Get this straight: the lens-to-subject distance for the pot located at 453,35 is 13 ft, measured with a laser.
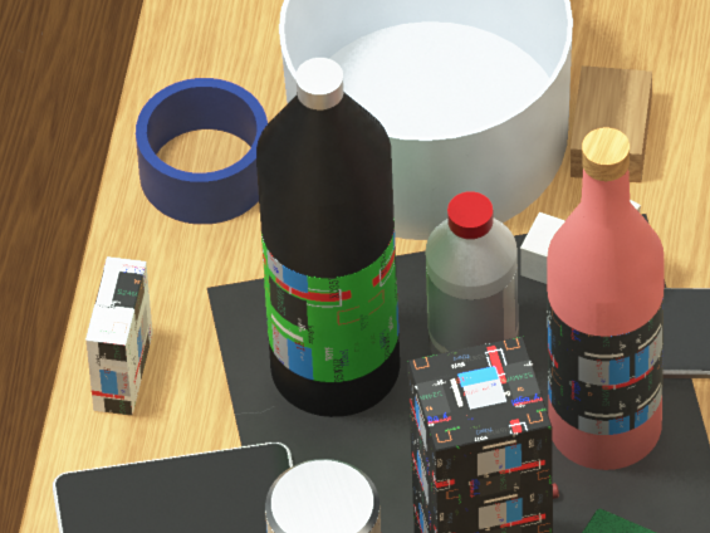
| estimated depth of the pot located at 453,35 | 13 ft |
